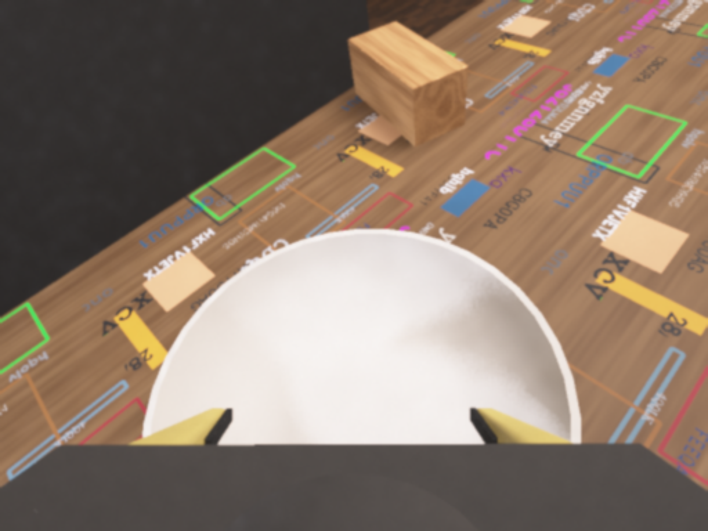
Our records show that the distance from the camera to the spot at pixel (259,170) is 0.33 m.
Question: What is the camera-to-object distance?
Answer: 0.33 m.

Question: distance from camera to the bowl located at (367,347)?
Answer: Approx. 0.22 m.

